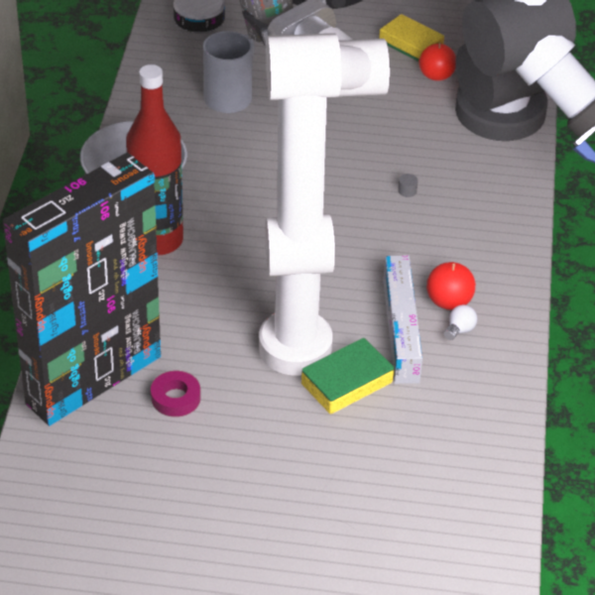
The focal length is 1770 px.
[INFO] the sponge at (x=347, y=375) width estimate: 0.07 metres.
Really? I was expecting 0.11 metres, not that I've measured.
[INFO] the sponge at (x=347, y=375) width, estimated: 0.07 metres.
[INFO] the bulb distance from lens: 2.41 metres.
